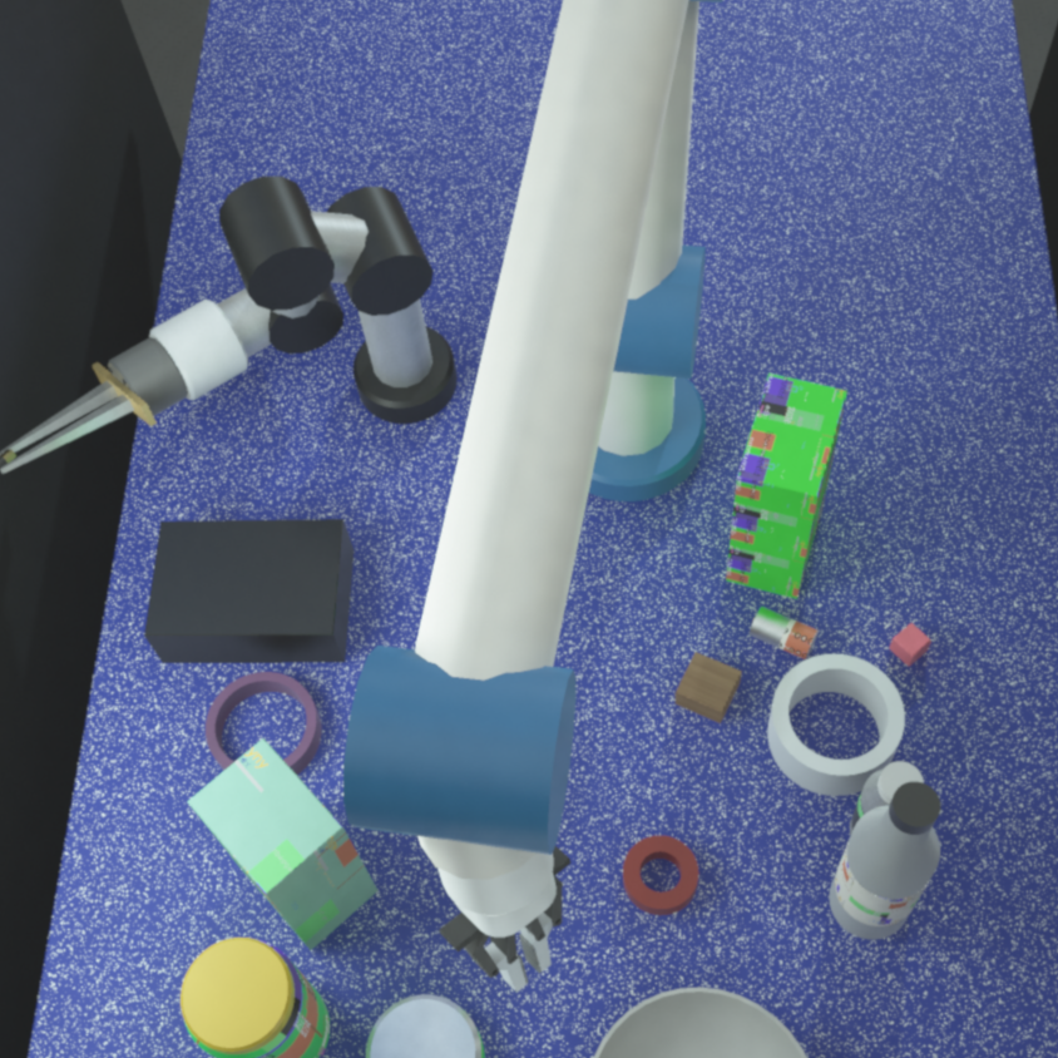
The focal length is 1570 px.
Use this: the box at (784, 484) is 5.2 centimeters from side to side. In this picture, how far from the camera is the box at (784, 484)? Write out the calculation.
True span: about 5.2 cm (as stated)
Endpoints: (737, 475), (824, 495)
Span in the image = sqrt((824 - 737)^2 + (495 - 475)^2) = 89 px
Distance = focal length * true span / span in the image = 1570 * 5.2 / 89 = 91.7 cm
